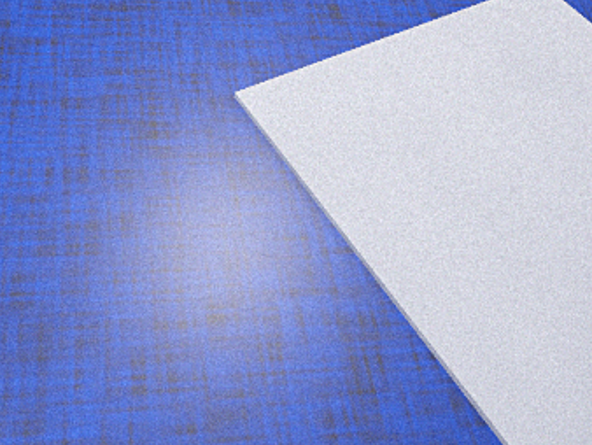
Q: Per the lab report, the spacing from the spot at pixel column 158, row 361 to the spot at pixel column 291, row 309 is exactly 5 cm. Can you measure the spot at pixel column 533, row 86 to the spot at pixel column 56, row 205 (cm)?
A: 22.4
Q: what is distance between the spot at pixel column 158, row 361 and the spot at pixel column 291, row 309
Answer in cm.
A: 5
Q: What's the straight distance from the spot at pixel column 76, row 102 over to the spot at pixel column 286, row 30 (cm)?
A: 10.8
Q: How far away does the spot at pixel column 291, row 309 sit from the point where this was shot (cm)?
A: 22.1
